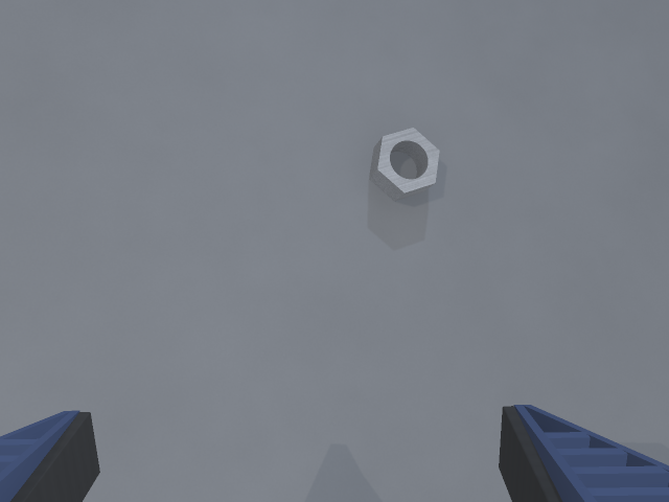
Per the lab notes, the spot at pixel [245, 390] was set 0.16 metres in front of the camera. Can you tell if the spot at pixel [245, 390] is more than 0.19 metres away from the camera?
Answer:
No
